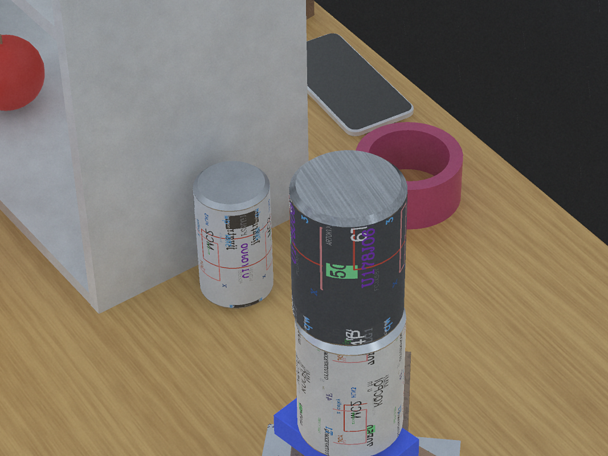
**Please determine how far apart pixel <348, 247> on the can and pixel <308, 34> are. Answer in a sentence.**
My estimate is 32.9 inches.

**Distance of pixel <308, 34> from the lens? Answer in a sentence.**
I'd estimate 75.3 inches.

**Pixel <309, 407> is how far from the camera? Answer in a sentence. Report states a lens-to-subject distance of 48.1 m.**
I think there's been a mix-up: it looks like 48.1 inches, not 48.1 m.

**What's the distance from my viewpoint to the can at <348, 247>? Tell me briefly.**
Roughly 43.6 inches.

